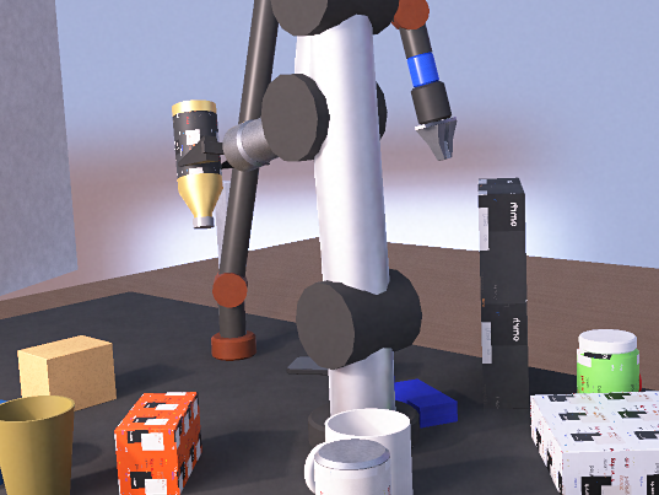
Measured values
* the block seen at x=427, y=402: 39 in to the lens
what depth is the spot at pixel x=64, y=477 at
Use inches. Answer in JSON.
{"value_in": 32.8}
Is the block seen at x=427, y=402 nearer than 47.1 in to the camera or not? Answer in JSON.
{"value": true}
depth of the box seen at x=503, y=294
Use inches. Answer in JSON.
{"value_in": 39.5}
